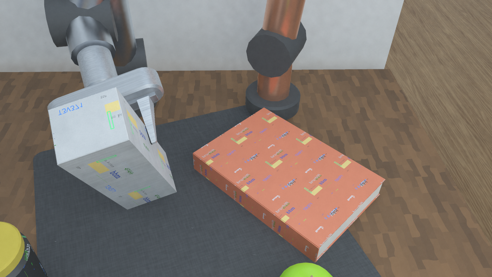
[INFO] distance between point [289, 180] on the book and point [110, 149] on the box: 29cm
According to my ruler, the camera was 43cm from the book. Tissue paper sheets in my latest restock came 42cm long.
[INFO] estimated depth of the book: 43cm
